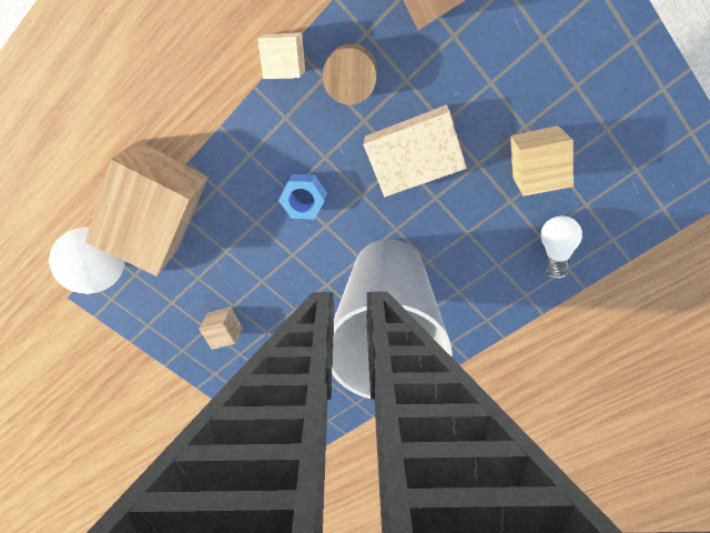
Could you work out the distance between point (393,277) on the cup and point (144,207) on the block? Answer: 7.7 in or so.
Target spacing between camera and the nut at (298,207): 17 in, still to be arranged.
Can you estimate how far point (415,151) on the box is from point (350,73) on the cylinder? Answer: That's roughly 2.8 in.
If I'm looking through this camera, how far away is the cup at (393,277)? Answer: Roughly 14 in.
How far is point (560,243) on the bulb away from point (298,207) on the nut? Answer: Just about 8.3 in.
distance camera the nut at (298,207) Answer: Estimated at 15.9 in.
